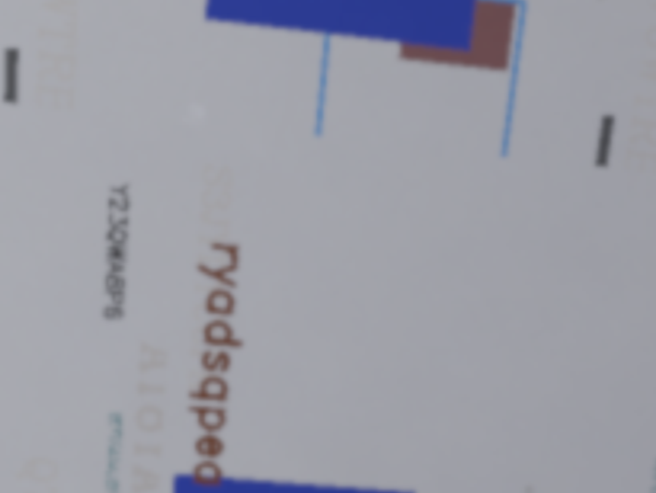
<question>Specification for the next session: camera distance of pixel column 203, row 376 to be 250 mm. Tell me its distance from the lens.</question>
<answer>roughly 208 mm</answer>
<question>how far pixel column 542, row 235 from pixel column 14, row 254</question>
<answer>roughly 86 mm</answer>
